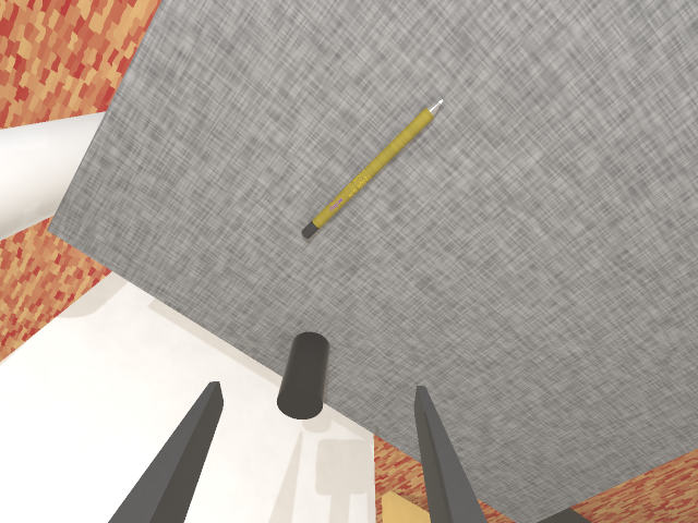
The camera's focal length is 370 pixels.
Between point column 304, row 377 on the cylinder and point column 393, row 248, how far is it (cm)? 13 centimeters
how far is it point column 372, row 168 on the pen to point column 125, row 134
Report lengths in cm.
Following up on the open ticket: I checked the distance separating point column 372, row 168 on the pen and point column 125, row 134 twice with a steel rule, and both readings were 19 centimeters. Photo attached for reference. 19 centimeters
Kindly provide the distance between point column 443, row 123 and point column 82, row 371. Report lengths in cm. 62 centimeters
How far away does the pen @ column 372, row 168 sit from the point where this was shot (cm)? 28 centimeters
